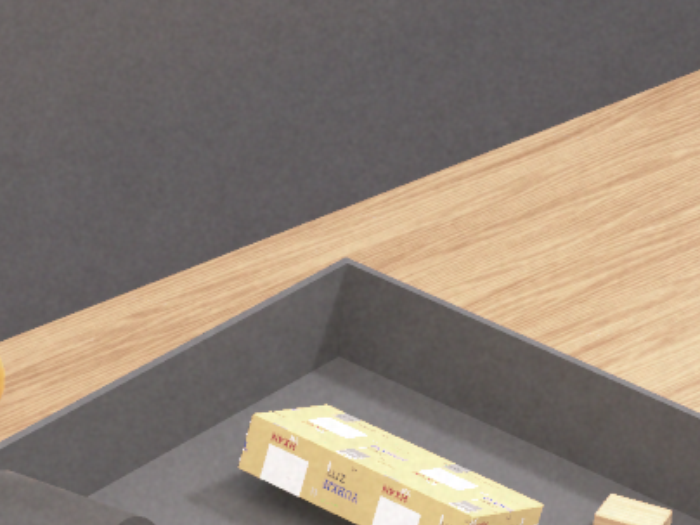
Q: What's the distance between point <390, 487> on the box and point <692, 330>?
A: Roughly 1.3 ft.
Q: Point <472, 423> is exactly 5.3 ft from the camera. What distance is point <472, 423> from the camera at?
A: The camera is 5.3 ft from point <472, 423>.
